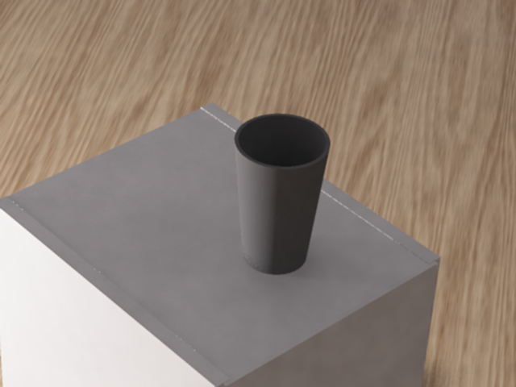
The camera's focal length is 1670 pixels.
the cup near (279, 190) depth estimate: 4.1 feet
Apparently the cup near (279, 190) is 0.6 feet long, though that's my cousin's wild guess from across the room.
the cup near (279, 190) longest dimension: 0.4 feet
